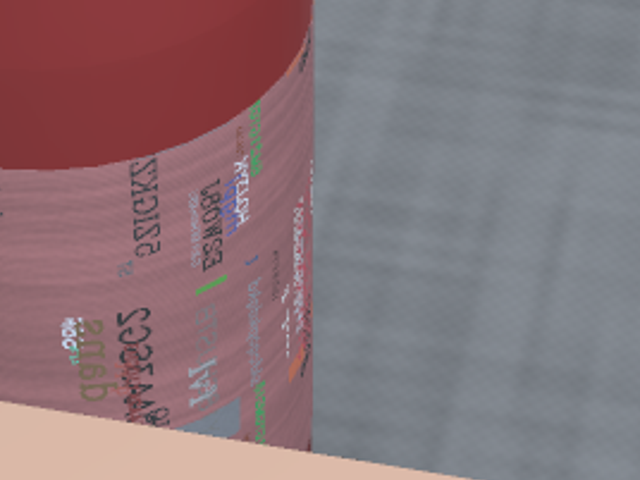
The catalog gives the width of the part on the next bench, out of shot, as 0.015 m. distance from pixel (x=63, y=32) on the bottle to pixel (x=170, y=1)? 0.013 m
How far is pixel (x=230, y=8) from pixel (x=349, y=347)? 0.117 m
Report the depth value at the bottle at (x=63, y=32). 0.292 m
